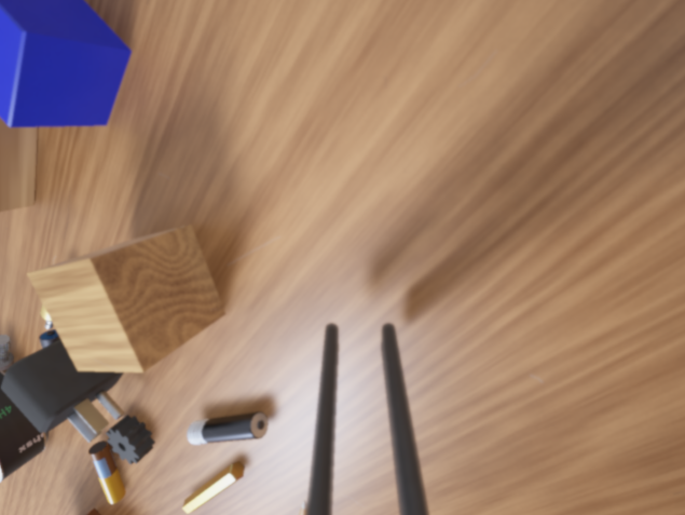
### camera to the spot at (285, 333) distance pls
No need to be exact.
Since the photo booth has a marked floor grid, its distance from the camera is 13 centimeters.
13 centimeters

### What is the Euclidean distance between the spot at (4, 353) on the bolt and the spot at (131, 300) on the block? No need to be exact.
20 centimeters

